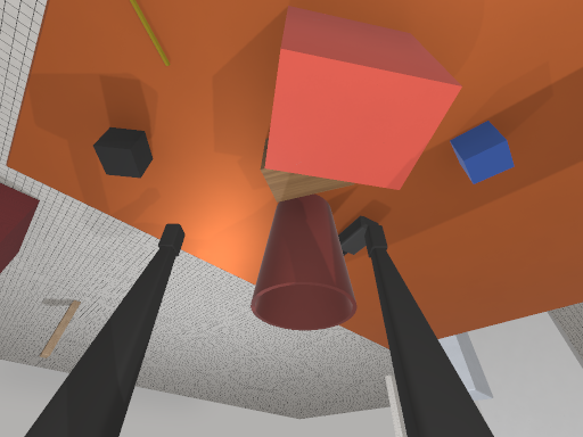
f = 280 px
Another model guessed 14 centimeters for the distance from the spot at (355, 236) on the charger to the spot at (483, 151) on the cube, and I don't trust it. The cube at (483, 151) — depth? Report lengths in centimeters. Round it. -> Roughly 18 centimeters.
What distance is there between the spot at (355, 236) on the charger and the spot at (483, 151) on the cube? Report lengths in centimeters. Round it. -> 12 centimeters or so.
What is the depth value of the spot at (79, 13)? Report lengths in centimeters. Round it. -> The spot at (79, 13) sits about 16 centimeters away.
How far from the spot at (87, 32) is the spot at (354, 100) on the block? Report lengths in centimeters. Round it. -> Just about 16 centimeters.
